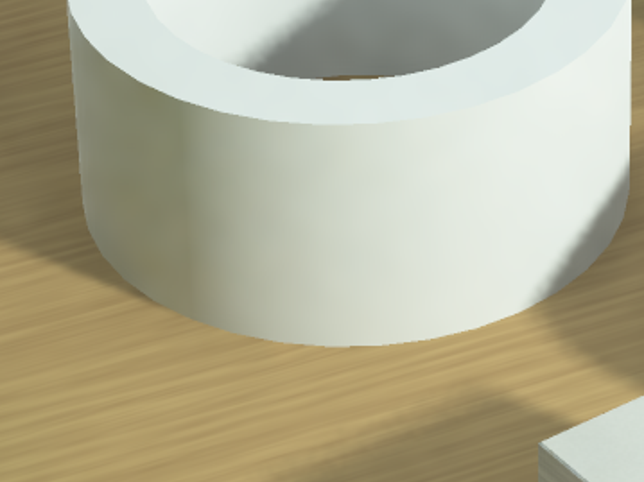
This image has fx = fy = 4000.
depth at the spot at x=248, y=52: 78.3 cm
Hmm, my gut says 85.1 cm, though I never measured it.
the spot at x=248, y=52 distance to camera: 78.3 cm
